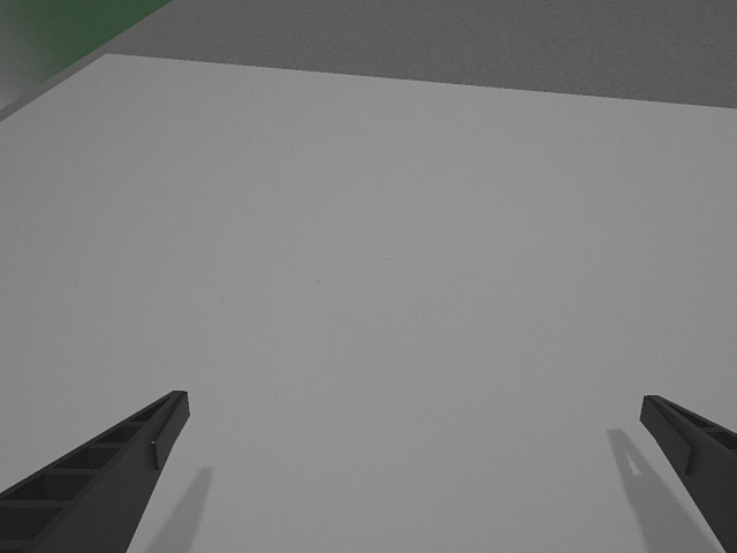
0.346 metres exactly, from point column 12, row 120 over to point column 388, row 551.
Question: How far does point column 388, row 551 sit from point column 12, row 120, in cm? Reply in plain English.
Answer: The stated value is 34.6 cm.

